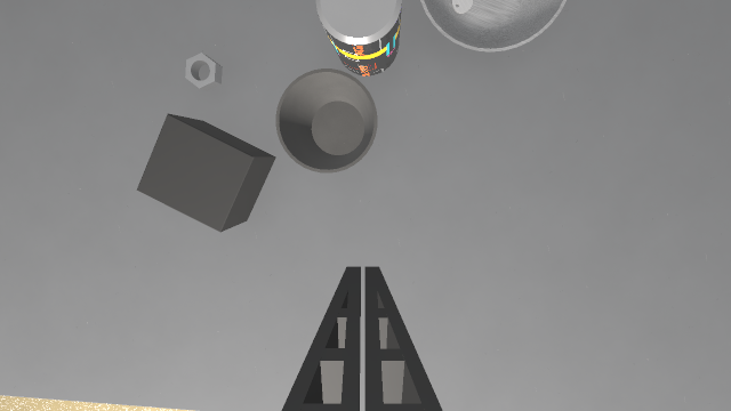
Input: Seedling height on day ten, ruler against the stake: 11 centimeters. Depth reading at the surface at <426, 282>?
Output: roughly 43.8 centimeters
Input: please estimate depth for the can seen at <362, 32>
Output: roughly 29.3 centimeters
